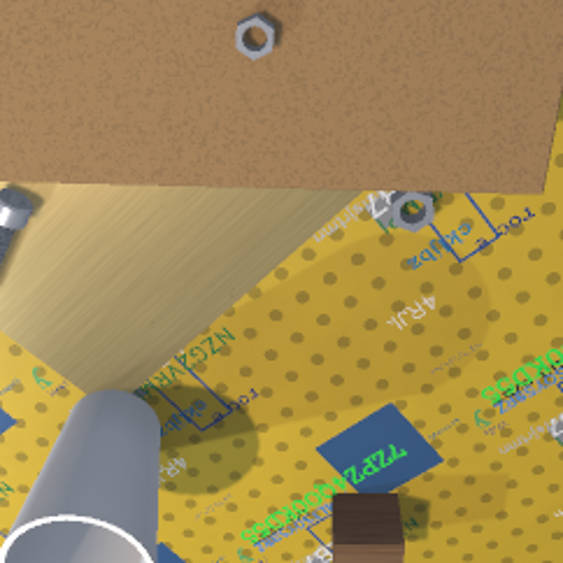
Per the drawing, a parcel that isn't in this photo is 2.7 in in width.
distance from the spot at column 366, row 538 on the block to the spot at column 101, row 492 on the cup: 6.4 in.
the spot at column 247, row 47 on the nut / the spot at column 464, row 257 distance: 7.2 in.
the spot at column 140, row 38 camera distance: 13.2 in.
